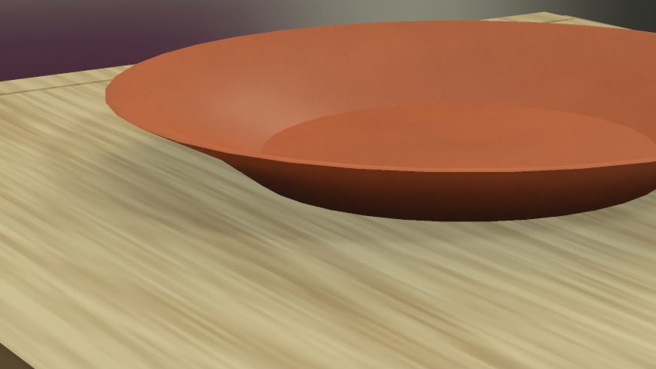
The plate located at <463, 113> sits 496 millimetres from the camera.
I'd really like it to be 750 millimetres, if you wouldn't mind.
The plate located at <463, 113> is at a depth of 496 millimetres.
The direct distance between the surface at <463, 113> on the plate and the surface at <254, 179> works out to 90 millimetres.
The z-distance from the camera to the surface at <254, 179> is 428 millimetres.
